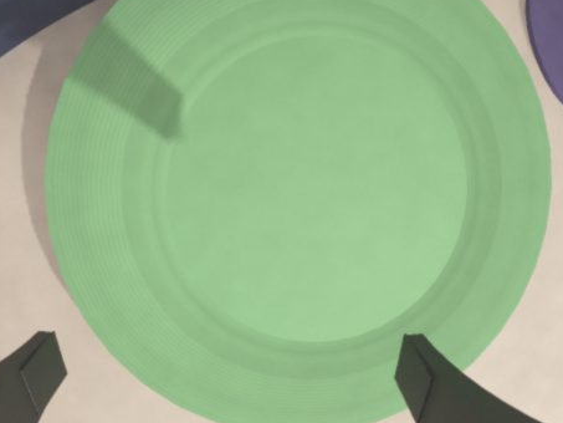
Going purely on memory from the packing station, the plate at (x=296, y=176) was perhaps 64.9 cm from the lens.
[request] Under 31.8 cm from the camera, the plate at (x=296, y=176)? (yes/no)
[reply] Yes
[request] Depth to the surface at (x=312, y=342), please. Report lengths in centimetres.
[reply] 15.7
